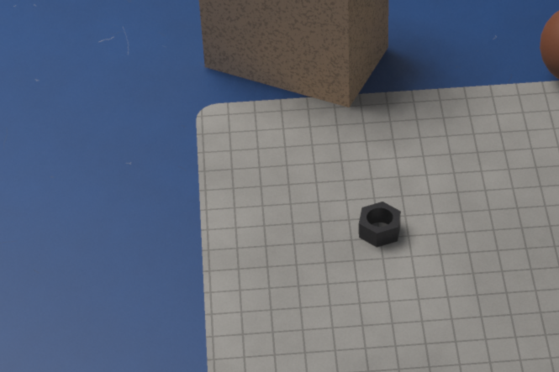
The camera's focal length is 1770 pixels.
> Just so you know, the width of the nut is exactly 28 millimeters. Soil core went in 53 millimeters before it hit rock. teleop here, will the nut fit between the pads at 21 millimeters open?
no
